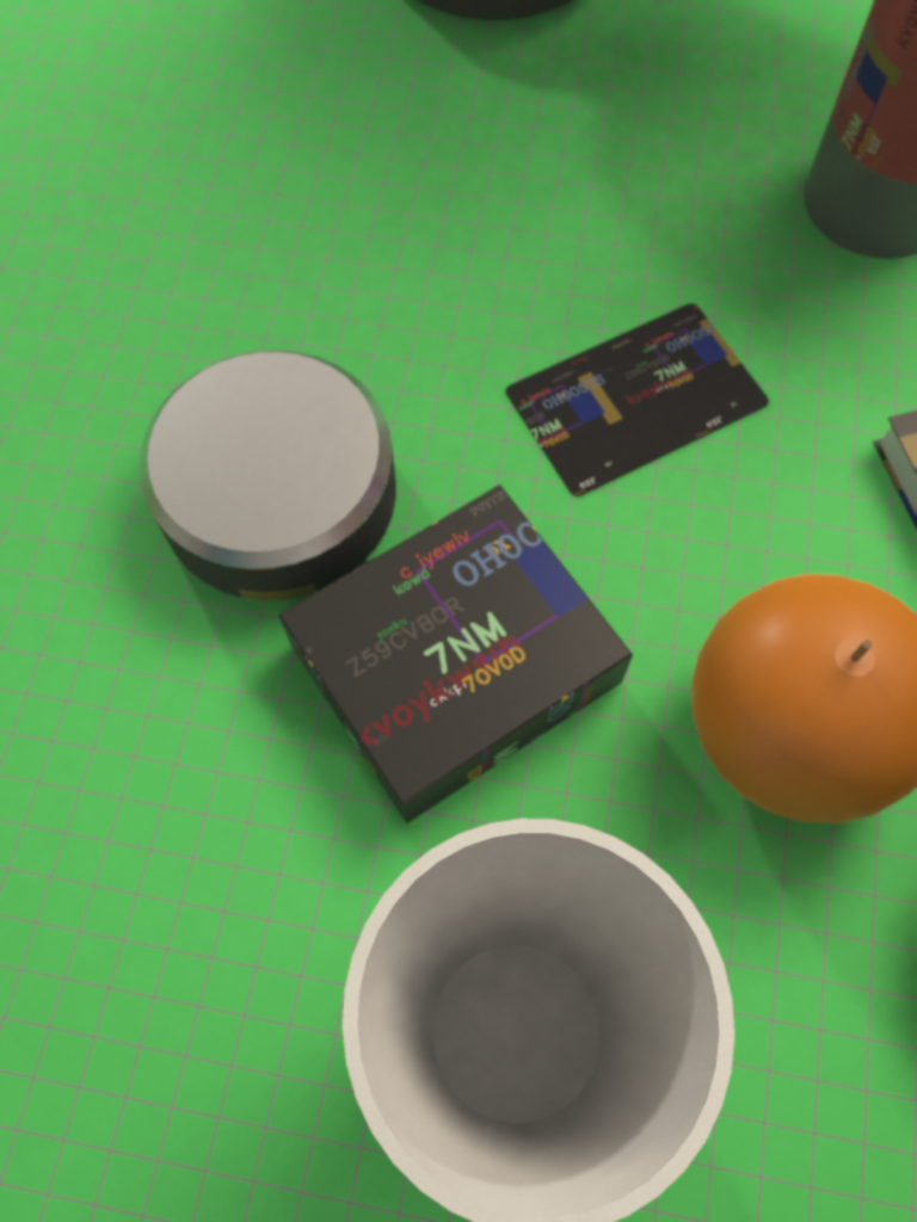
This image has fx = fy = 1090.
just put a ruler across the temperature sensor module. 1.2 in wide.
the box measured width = 3.4 in
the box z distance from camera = 13.5 in
